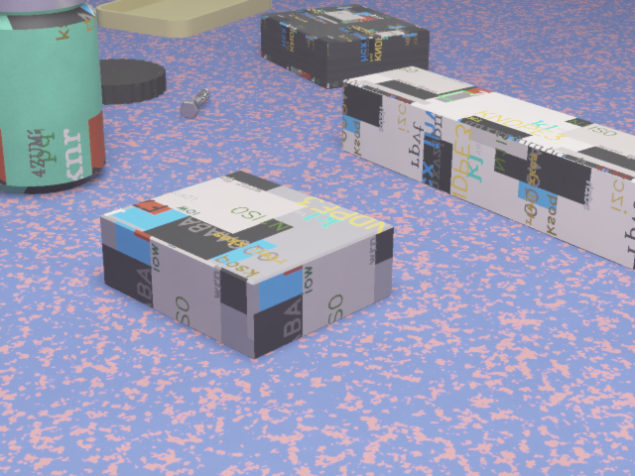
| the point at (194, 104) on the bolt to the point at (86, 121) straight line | 11 centimeters |
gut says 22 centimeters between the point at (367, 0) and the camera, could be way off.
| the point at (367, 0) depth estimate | 93 centimeters |
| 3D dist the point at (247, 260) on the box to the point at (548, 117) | 19 centimeters |
